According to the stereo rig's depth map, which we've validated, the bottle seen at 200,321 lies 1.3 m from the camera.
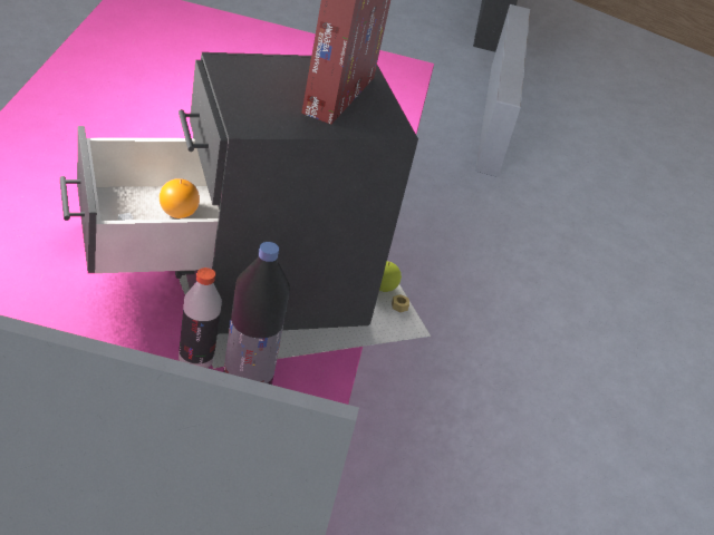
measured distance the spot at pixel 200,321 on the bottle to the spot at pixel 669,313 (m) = 1.48
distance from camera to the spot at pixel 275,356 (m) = 1.3
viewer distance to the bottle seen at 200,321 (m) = 1.3
